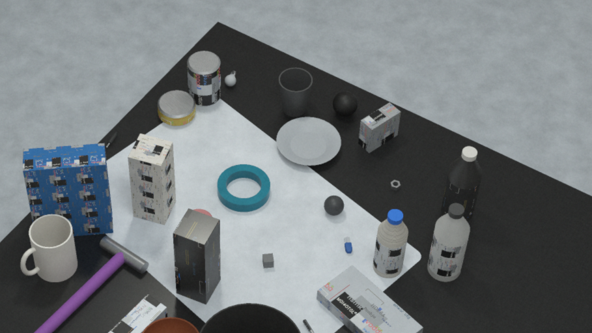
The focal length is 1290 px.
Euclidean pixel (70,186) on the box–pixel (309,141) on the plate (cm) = 58
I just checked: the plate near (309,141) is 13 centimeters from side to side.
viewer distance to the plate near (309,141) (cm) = 262
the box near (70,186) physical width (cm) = 15
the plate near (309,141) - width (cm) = 13
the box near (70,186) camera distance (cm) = 234
